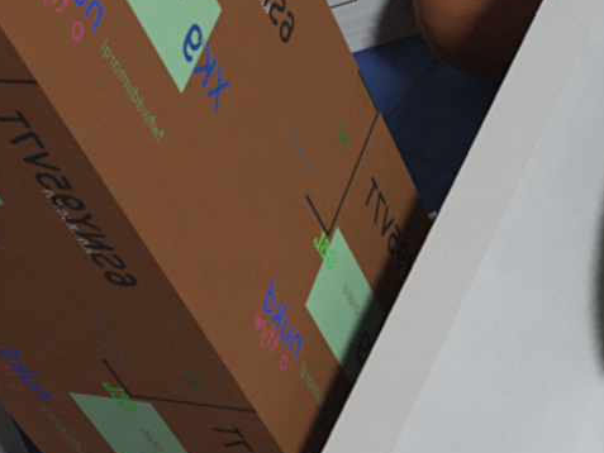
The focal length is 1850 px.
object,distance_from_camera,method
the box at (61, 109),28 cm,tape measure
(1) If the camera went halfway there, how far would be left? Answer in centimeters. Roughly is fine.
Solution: That would be 14 cm.
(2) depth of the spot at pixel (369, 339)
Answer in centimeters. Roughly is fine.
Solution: The camera is 38 cm from the spot at pixel (369, 339).
